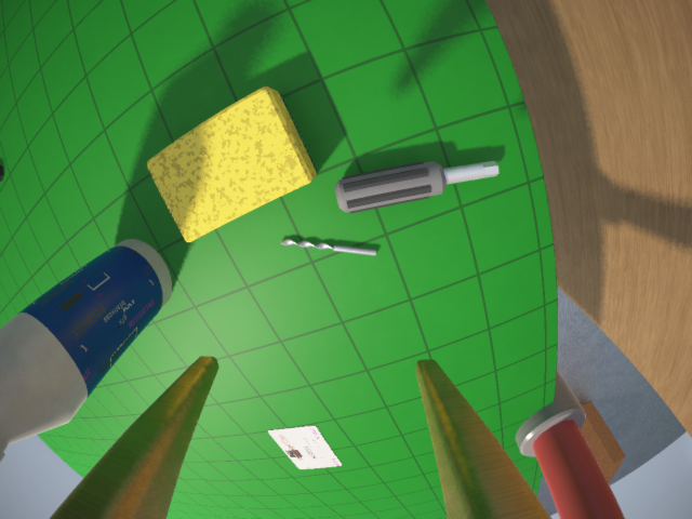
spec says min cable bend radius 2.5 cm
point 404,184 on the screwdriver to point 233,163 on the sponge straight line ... 9.3 cm.
